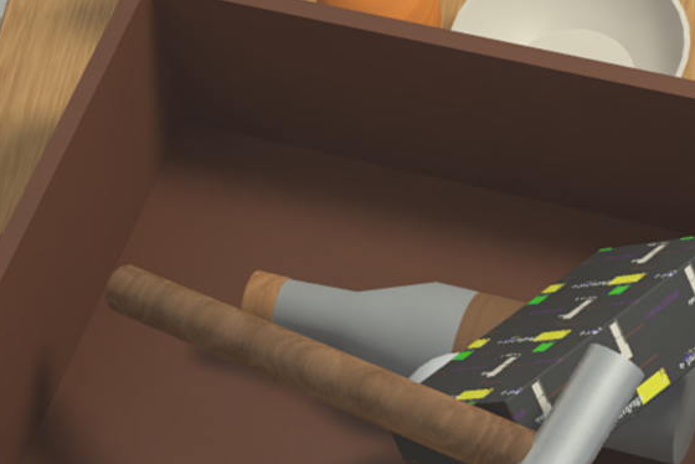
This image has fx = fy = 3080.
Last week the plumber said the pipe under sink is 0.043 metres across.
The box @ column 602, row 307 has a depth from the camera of 1.4 metres.
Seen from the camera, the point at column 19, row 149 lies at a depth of 1.68 metres.
